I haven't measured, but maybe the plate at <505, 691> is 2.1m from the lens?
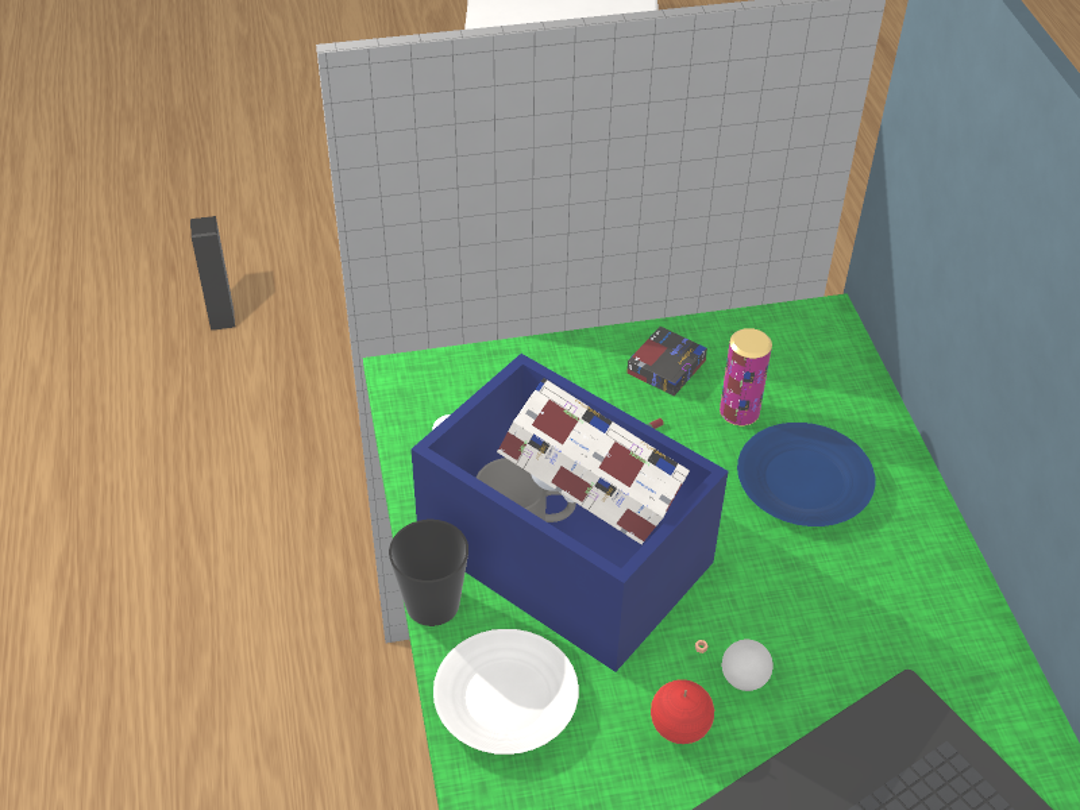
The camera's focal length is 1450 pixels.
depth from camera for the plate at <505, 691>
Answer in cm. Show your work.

Actual size ~ 15.9 cm
Endpoints: (434, 691), (577, 691)
Apparent size = 577 - 434 = 143 px
Depth = focal length * actual size / apparent size = 1450 * 15.9 / 143 = 161.2 cm
